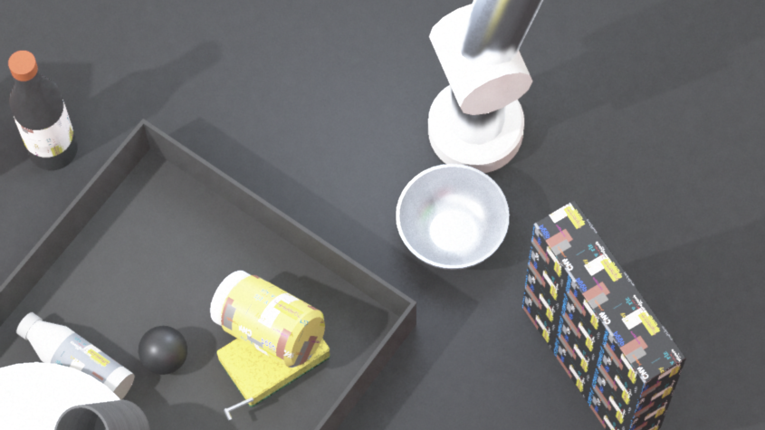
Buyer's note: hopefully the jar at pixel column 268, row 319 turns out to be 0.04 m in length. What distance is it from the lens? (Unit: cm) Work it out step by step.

Actual span ≈ 13.3 cm
Edges: (217, 289), (318, 347)
Span in the image = √((318 - 217)² + (347 - 289)²) = 116 px
Focal length ≈ 2150 px
Depth = focal length × actual span / span in the image = 2150 × 13.3 / 116 = 246.5 cm
